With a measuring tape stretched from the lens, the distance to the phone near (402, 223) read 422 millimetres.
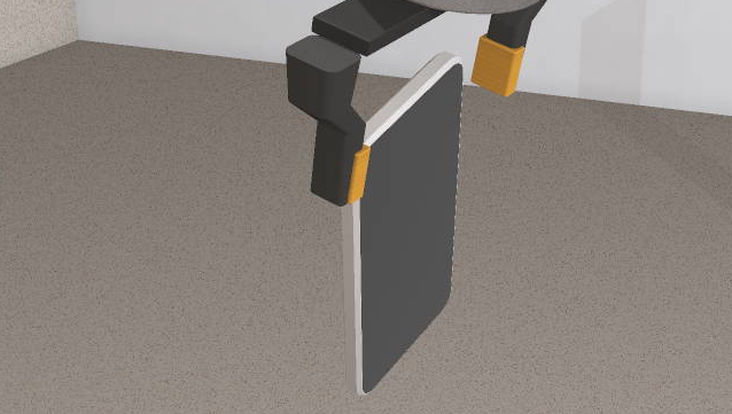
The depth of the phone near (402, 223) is 422 millimetres.
